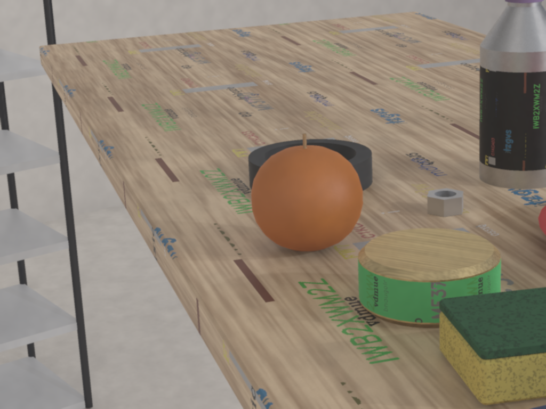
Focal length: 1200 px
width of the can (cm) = 8.3
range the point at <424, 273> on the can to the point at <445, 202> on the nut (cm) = 20.8
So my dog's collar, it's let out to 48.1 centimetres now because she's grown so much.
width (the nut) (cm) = 2.6
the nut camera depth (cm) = 88.2
